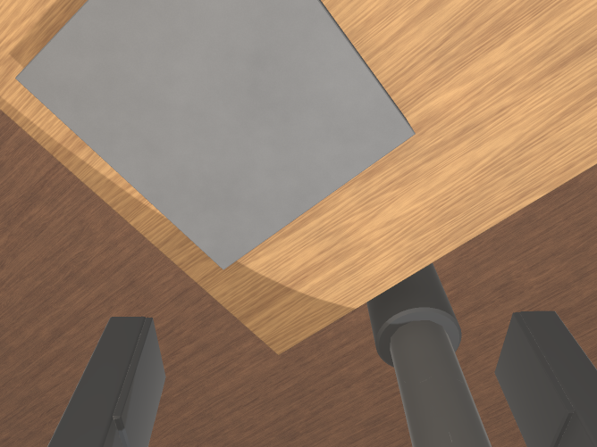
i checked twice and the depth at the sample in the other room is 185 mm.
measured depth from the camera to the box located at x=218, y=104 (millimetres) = 376
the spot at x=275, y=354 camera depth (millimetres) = 1785
